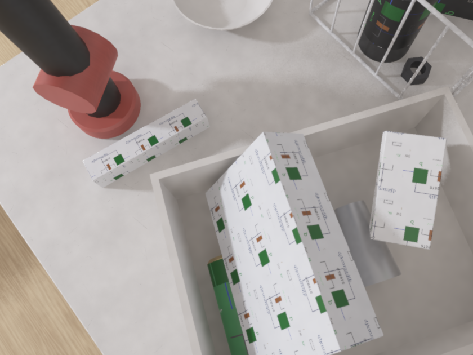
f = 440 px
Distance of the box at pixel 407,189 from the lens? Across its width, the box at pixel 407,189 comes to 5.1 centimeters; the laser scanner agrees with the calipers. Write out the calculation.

Actual span ~ 5.1 cm (as stated)
Endpoints: (375, 184), (438, 194)
Span in the image = sqrt((438 - 375)**2 + (194 - 184)**2) = 64 px
Distance = focal length * actual span / span in the image = 440 * 5.1 / 64 = 35.1 cm
